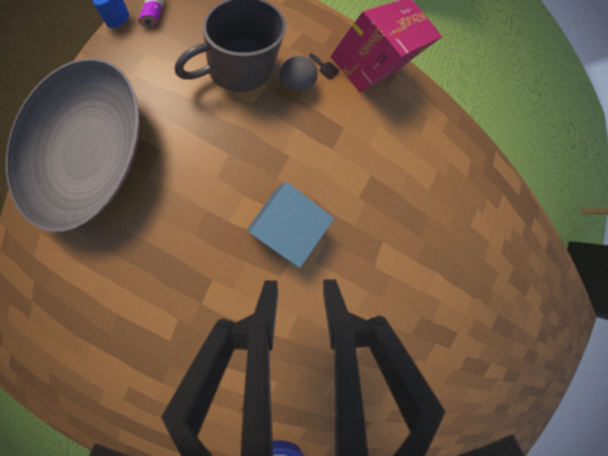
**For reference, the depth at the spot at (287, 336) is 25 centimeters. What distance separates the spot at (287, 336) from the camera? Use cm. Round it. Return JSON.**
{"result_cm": 25}

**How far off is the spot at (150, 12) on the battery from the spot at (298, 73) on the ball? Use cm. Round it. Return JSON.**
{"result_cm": 17}

